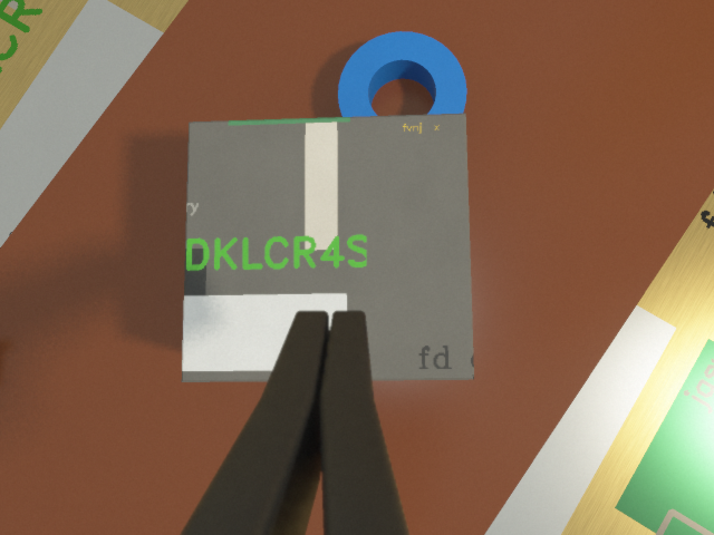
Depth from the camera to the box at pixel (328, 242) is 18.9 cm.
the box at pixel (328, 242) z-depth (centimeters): 18.9
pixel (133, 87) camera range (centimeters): 27.6
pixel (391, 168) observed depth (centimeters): 19
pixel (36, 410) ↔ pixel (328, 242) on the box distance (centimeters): 18.2
